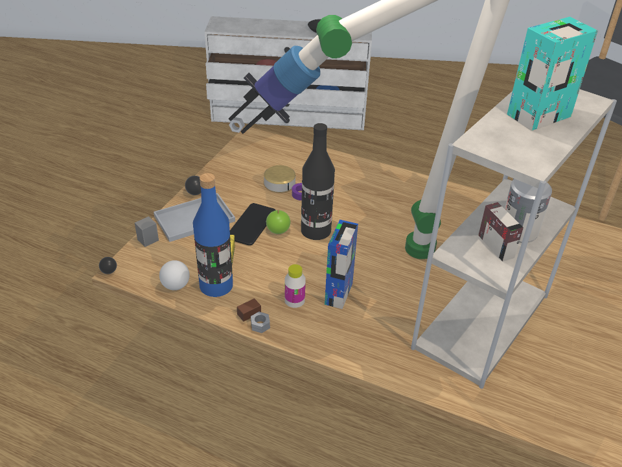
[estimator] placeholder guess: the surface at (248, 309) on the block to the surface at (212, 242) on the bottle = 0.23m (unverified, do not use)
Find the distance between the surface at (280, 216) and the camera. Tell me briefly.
Looks like 1.69m.
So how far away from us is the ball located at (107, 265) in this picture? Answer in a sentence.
I'd estimate 1.58m.
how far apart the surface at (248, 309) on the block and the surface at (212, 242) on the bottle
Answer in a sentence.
That's roughly 0.17m.
